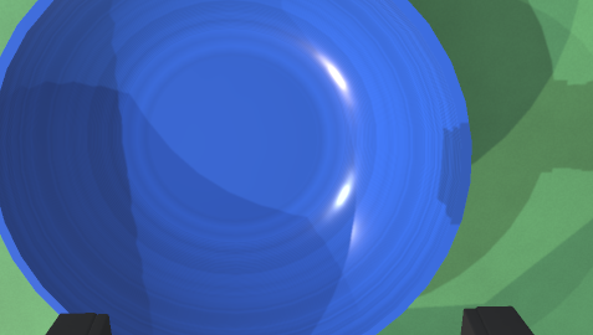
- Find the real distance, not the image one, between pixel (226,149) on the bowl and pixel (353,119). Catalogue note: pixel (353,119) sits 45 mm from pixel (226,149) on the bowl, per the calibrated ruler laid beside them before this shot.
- 45 mm
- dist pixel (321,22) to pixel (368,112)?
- 34 mm
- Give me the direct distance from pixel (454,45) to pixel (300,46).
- 52 mm
